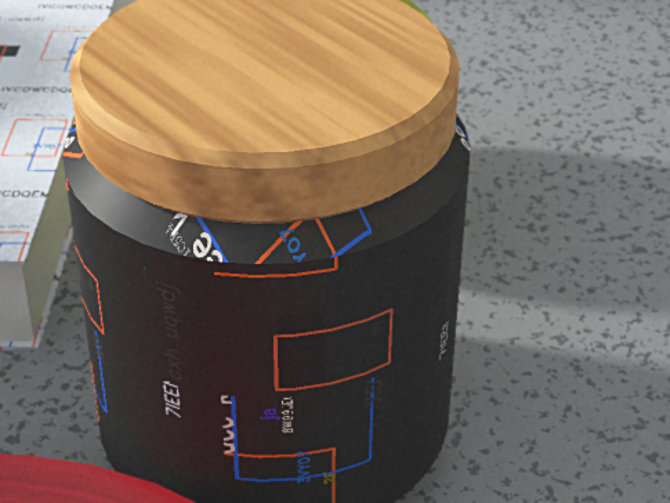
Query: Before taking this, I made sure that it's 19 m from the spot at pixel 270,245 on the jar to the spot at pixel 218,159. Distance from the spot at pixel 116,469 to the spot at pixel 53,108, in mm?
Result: 125 millimeters
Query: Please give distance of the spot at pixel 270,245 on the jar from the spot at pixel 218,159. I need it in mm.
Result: 19 m can't be right. It looks like about 19 millimeters.
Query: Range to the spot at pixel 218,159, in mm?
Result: 227 millimeters
